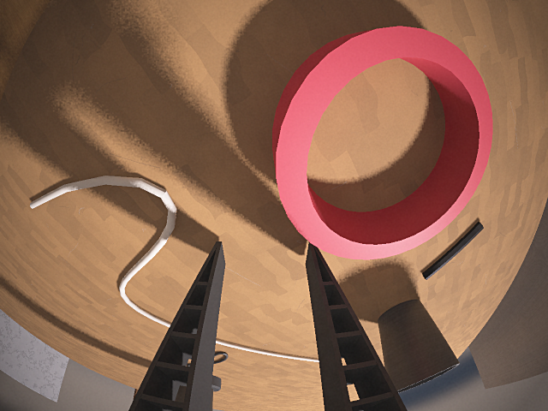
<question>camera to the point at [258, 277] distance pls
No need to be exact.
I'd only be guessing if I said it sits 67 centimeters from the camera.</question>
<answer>approx. 14 centimeters</answer>
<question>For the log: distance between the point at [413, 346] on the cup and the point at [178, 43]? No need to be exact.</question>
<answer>approx. 24 centimeters</answer>
